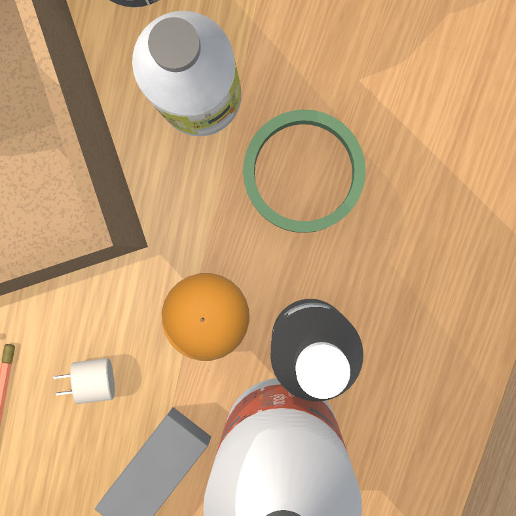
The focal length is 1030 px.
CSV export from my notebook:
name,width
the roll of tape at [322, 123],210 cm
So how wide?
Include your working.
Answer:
210 cm can't be right, so I'll go by the picture.
Depth: about 77.9 cm
Edges: (249, 198), (358, 143)
Apparent span = sqrt((358 - 249)^2 + (198 - 143)^2) = 122 px
True span = depth * apparent span / focal length = 77.9 * 122 / 1030 = 9.2 cm
